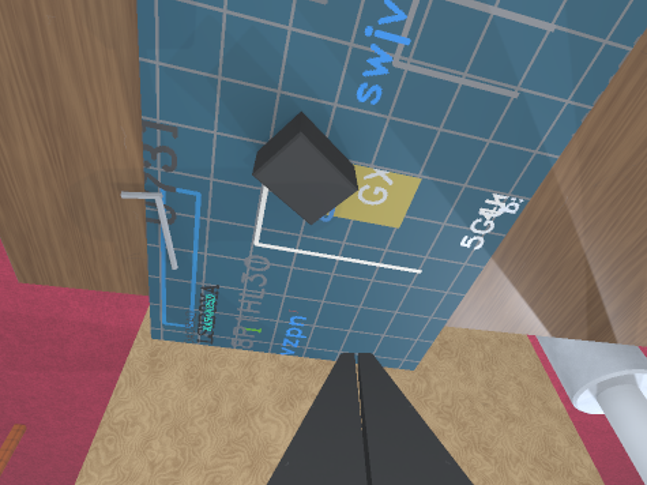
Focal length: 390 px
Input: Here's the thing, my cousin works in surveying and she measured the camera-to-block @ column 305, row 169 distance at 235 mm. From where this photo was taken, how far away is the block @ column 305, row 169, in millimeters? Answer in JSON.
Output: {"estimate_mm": 235}
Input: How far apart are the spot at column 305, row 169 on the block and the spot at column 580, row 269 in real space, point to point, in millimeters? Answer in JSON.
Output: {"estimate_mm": 265}
